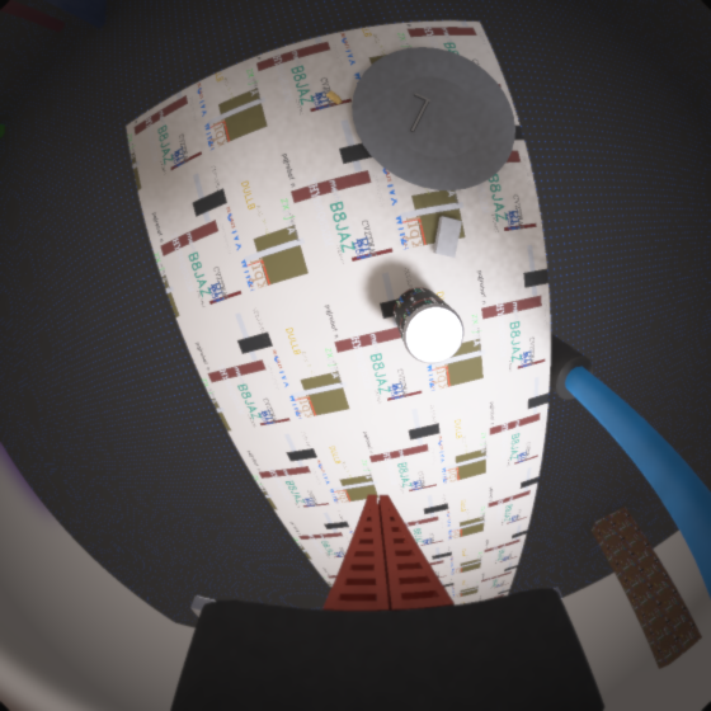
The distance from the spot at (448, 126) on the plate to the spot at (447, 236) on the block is 16.7 centimeters.
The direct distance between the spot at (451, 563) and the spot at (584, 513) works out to 190.5 centimeters.
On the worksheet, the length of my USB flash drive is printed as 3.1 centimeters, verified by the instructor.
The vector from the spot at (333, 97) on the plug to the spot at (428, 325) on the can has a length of 33.8 centimeters.
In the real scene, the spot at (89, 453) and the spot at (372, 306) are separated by 236.7 centimeters, point to point.
